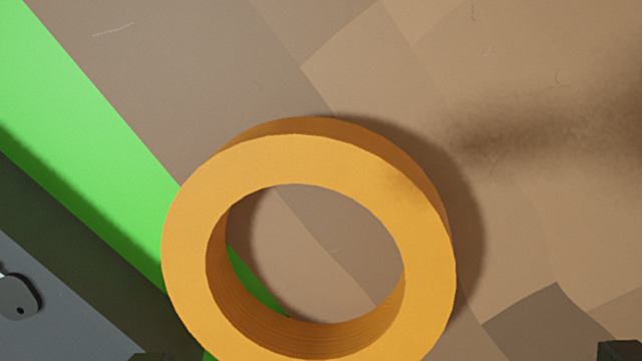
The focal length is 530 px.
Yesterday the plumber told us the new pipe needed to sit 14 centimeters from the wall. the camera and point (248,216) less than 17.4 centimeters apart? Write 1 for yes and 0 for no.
0
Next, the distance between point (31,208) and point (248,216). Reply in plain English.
~9 centimeters
